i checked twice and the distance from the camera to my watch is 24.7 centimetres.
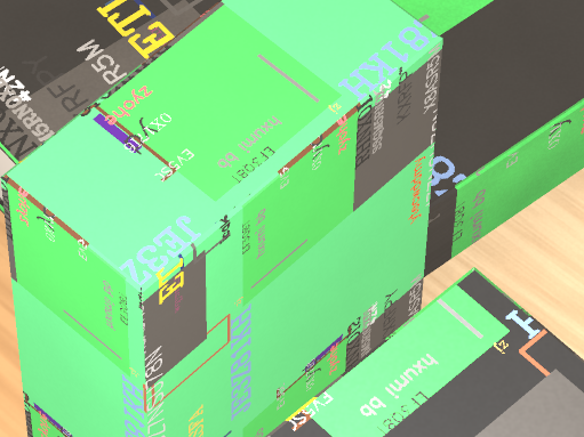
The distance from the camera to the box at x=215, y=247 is 63.5 centimetres.
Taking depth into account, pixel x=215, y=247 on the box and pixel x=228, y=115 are 2.7 centimetres apart.
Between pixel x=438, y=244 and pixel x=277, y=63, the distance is 18.9 centimetres.
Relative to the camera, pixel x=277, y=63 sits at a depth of 65.2 centimetres.
